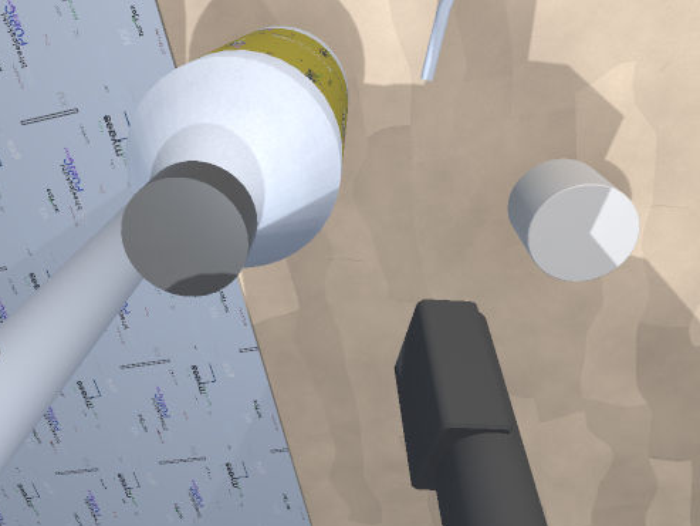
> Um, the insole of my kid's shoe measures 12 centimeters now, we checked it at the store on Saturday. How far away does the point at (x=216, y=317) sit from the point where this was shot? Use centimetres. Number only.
142.1
